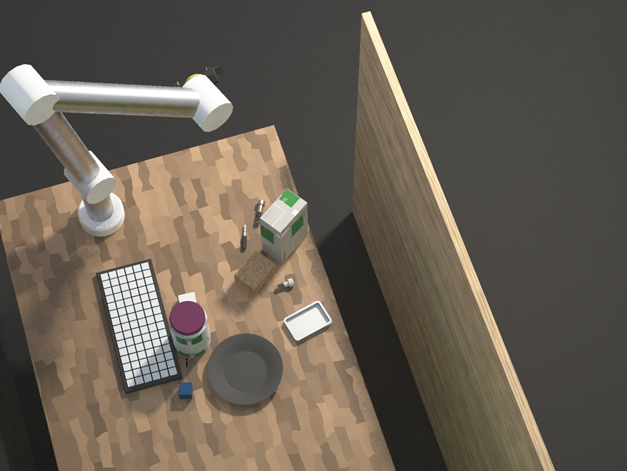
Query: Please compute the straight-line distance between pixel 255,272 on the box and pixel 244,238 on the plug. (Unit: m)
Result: 0.1 m
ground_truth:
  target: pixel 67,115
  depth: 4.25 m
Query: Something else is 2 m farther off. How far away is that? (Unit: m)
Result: 6.25 m
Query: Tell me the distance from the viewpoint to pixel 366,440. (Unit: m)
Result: 3.16 m
